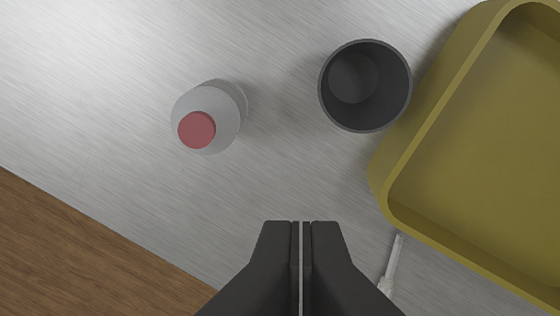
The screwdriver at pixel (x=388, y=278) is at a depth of 55.1cm.
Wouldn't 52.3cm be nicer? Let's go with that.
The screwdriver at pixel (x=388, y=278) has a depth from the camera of 55.1cm.
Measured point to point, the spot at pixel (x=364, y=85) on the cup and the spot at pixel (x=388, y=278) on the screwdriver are 22.6cm apart.
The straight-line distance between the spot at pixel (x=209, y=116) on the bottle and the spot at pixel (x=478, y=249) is 34.8cm.
